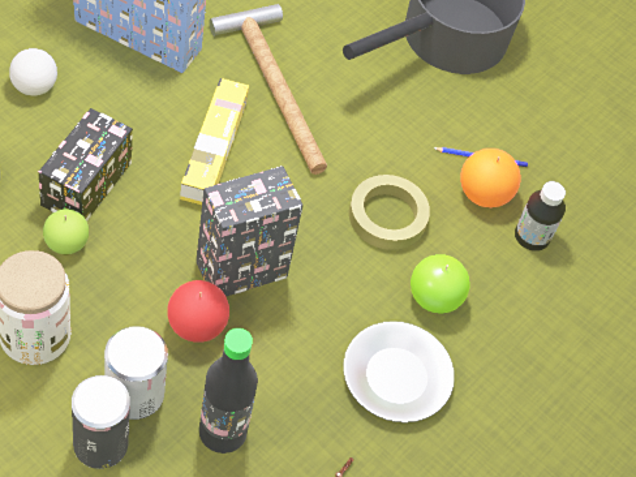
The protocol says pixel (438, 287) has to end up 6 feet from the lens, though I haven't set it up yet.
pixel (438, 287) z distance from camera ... 5.6 feet
